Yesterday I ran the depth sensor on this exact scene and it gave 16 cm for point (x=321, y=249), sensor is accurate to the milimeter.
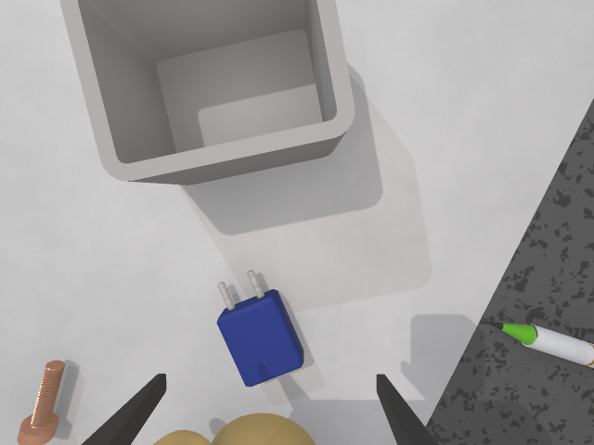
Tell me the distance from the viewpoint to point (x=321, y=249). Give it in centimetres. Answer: 16 cm
